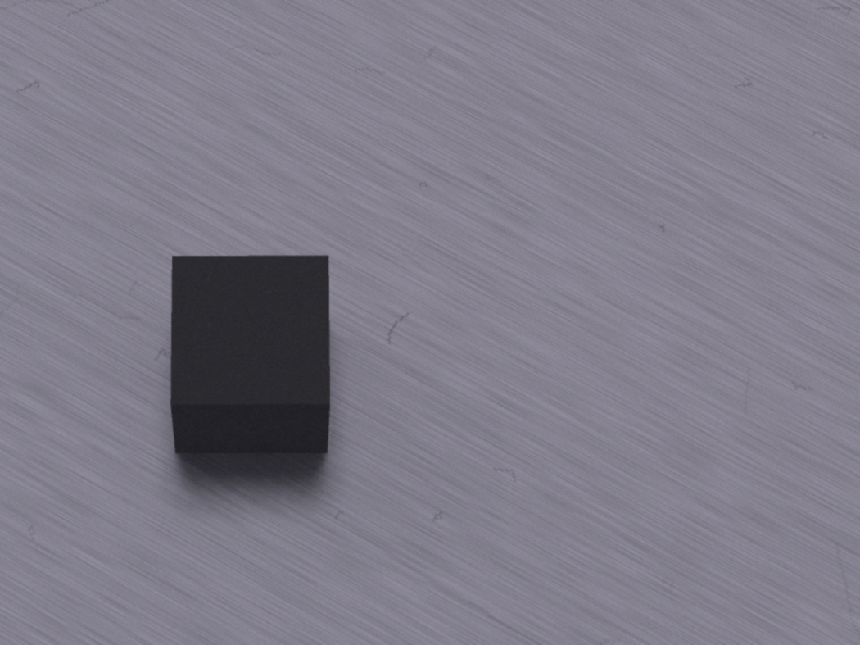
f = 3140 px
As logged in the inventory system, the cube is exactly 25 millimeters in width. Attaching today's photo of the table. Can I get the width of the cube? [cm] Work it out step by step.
Actual span: about 2.5 cm (given)
So the width is 2.5 cm.
